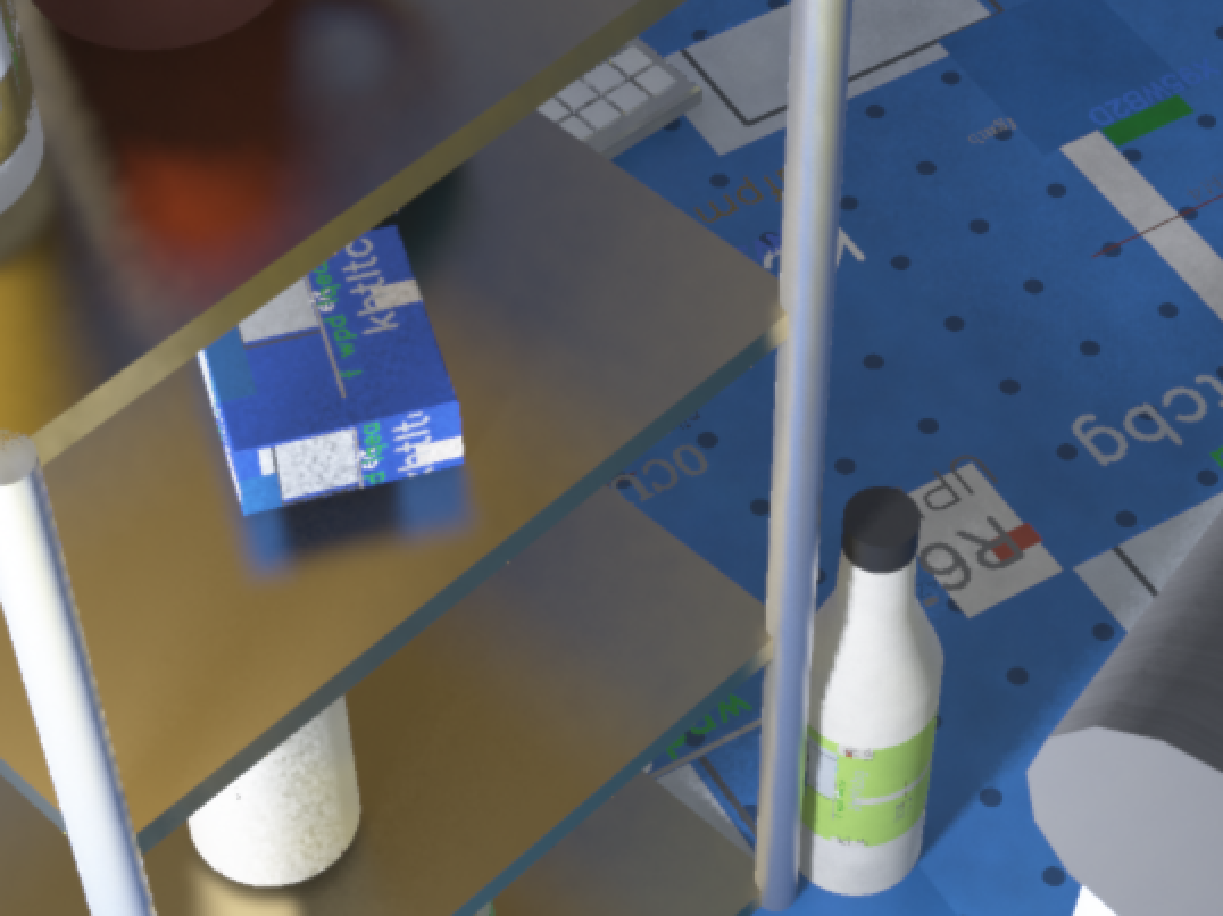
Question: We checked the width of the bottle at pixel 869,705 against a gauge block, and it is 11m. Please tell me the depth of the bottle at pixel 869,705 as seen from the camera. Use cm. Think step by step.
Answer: 11m can't be right, so I'll go by the picture.
Real size ≈ 5.1 cm
Edge pixels: (809, 687), (937, 695)
Size in the image = √((937 - 809)² + (695 - 687)²) = 128 px
Focal length ≈ 3140 px
Distance from the camera = focal length · real size / size in the image = 3140 · 5.1 / 128 = 125.1 cm
